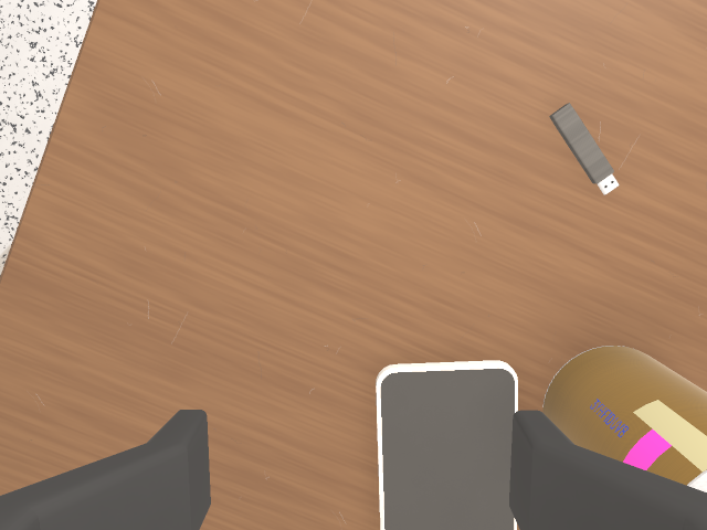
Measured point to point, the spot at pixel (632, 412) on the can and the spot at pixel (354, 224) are 14 cm apart.
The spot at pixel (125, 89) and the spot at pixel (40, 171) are 6 cm apart.
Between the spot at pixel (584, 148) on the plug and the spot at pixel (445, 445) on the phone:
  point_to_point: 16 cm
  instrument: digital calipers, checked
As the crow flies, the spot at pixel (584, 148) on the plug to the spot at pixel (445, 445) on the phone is 16 cm.
